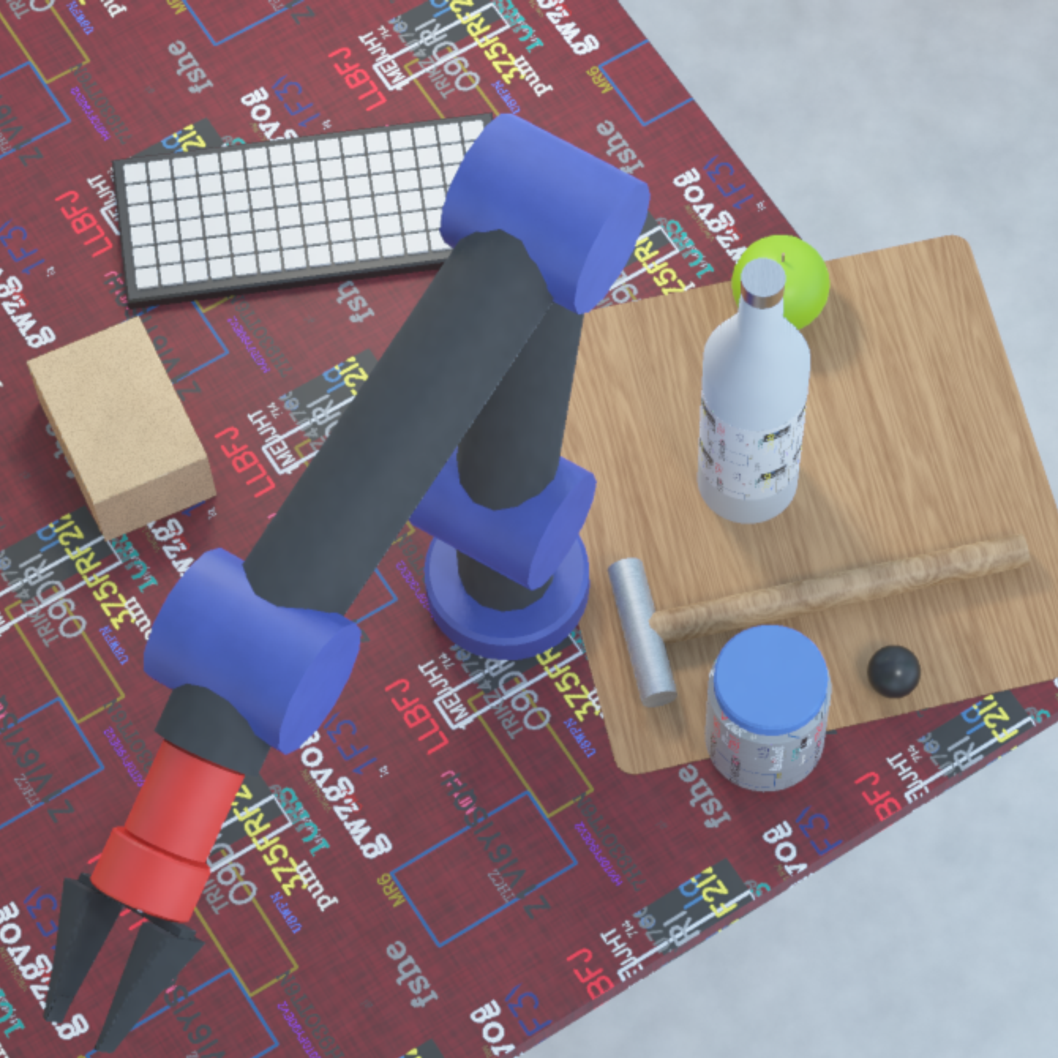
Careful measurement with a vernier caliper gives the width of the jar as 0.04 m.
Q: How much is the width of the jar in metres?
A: 0.04 m.
